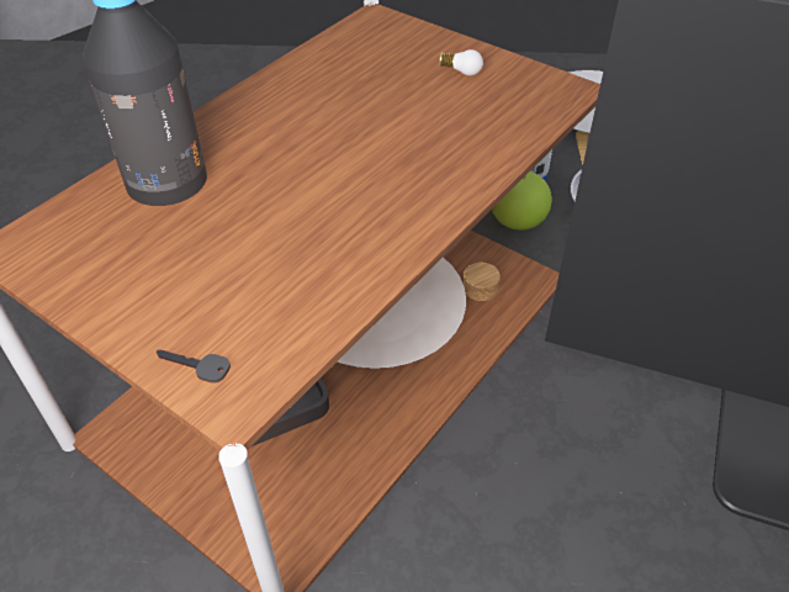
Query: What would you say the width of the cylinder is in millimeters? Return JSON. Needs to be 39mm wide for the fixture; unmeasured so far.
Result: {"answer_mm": 40}
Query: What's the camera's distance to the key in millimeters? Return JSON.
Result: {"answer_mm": 506}
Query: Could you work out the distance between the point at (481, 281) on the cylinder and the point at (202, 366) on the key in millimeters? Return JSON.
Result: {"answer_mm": 449}
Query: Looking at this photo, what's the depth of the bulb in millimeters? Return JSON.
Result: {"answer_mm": 737}
